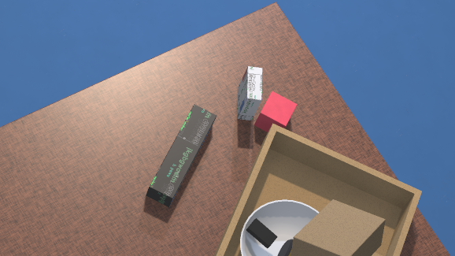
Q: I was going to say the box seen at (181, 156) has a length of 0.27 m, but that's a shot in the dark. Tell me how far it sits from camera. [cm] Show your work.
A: Real size ~ 19.3 cm
Edge pixels: (156, 201), (205, 110)
Apparent size = sqrt((205 - 156)**2 + (201 - 110)**2) = 103 px
Focal length ~ 1340 px
Distance from the camera = focal length * real size / apparent size = 1340 * 19.3 / 103 = 251.1 cm
